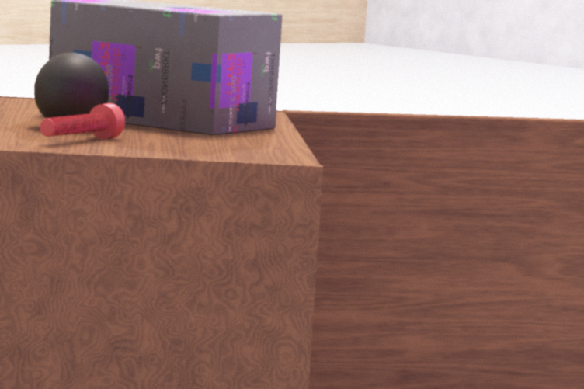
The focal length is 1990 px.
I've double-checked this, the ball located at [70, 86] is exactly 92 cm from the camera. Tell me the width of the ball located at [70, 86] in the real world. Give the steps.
Distance from the camera = 92.0 cm (given)
Edges: (34, 87), (107, 80)
Apparent size = sqrt((107 - 34)^2 + (87 - 80)^2) = 73 px
True size = distance from the camera * apparent size / focal length = 92.0 * 73 / 1990 = 3.4 cm
